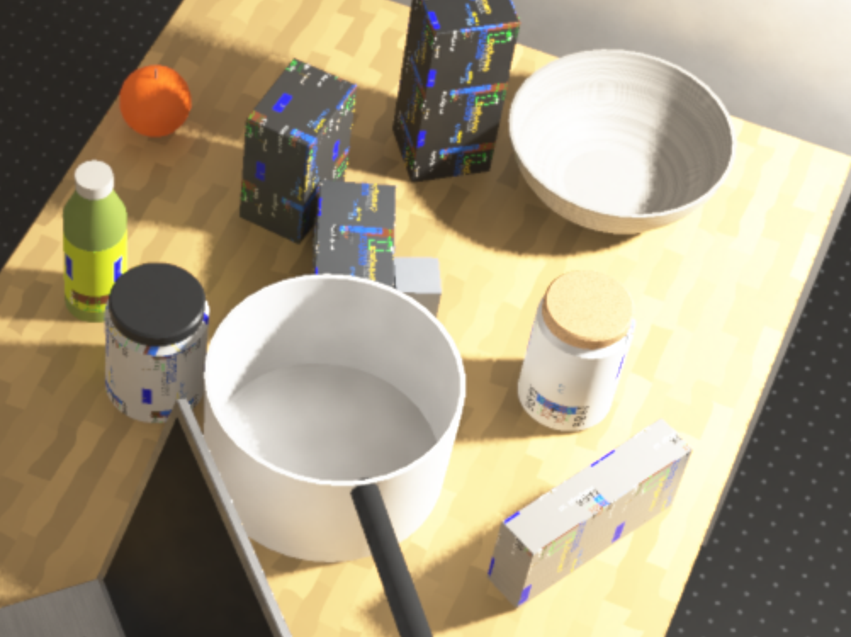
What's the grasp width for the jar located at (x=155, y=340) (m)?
Approx. 0.08 metres

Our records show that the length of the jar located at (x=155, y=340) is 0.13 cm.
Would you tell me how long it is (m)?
Roughly 0.13 metres. The 0.13 cm figure must have the wrong number or unit.

